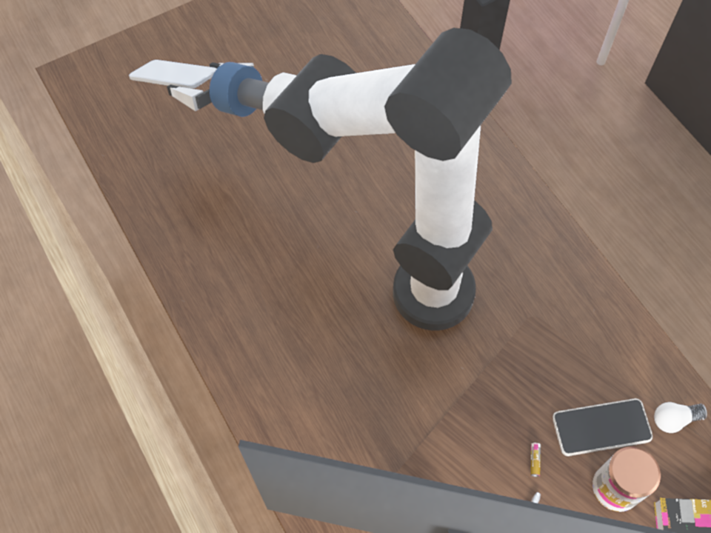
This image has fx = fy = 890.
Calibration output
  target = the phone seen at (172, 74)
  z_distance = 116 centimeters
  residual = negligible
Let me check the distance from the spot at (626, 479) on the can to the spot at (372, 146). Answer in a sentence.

It comes to 60 centimeters.

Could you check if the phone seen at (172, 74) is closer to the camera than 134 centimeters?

yes

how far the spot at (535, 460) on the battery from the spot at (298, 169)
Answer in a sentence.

I get 53 centimeters.

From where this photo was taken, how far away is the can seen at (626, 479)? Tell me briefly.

102 centimeters from the camera.

